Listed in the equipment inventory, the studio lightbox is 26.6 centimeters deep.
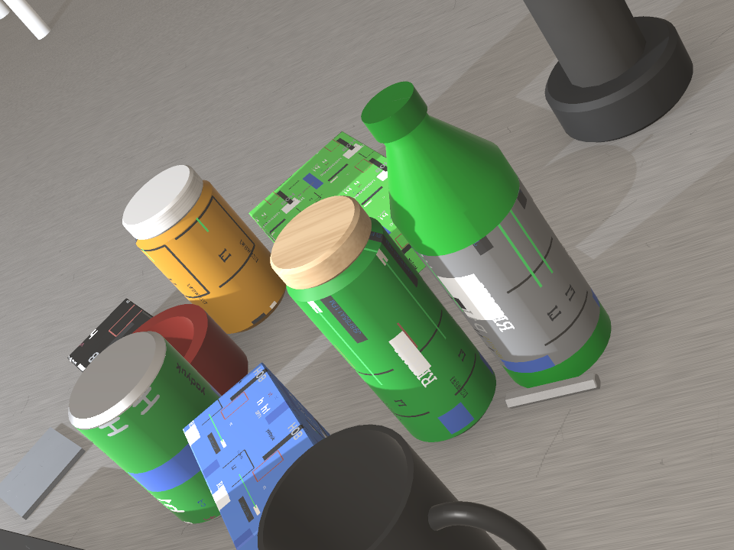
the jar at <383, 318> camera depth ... 56.2 centimeters
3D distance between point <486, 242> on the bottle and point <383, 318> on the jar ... 6.6 centimeters
